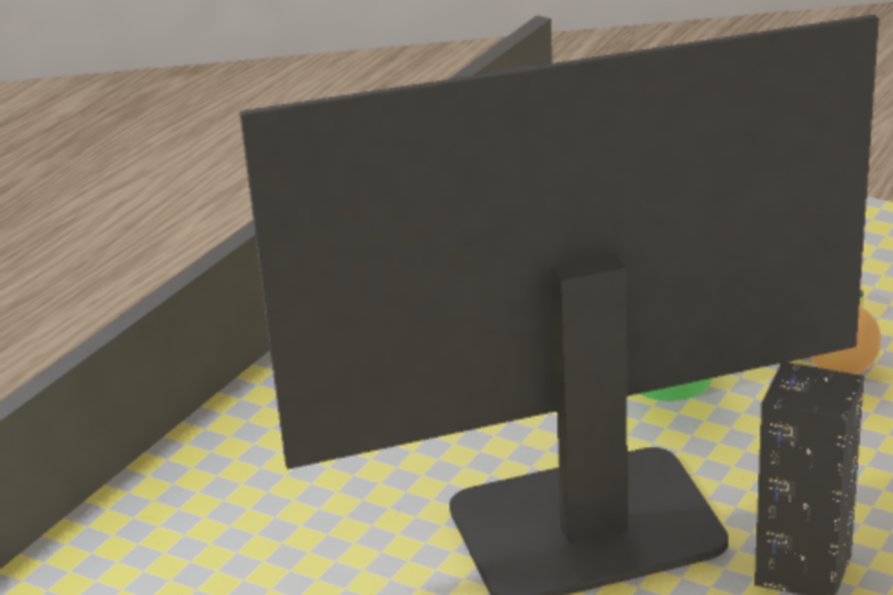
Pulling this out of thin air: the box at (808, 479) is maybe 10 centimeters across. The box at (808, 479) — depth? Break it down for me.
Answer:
Actual span ≈ 8.1 cm
Edges: (759, 478), (856, 485)
Apparent span = √((856 − 759)² + (485 − 478)²) = 97 px
Focal length ≈ 1950 px
Depth = focal length × actual span ÷ apparent span = 1950 × 8.1 ÷ 97 = 162.8 cm
